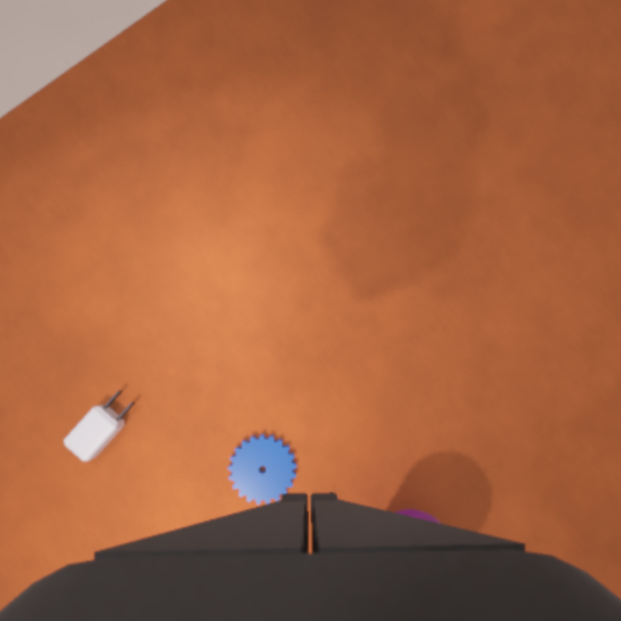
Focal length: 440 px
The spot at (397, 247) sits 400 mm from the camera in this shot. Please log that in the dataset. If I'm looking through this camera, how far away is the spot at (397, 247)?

It's 400 mm, as stated.

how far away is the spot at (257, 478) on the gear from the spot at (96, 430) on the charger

I get 136 mm.

